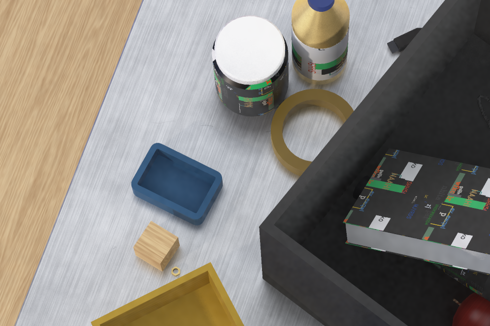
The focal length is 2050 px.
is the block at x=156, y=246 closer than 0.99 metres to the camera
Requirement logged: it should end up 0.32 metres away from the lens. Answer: No
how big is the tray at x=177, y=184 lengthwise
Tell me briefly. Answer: The span of the tray at x=177, y=184 along its longest direction is 0.1 metres.
